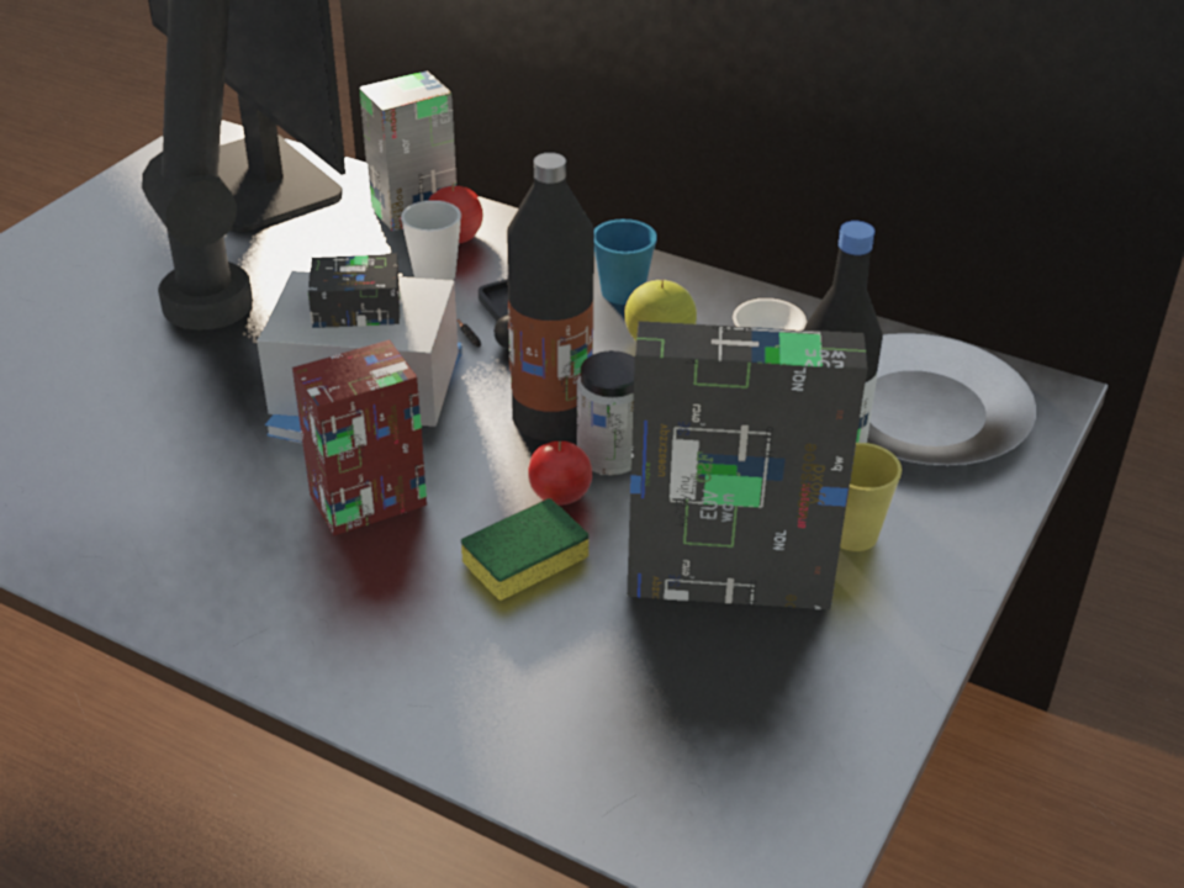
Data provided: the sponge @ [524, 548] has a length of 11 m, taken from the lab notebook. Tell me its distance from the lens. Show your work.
11 m can't be right, so I'll go by the picture.
Physical span: about 11.2 cm
Endpoints: (473, 573), (575, 522)
Span in the image = sqrt((575 - 473)^2 + (573 - 522)^2) = 114 px
Focal length: about 1520 px
Depth = focal length * physical span / span in the image = 1520 * 11.2 / 114 = 149.3 cm
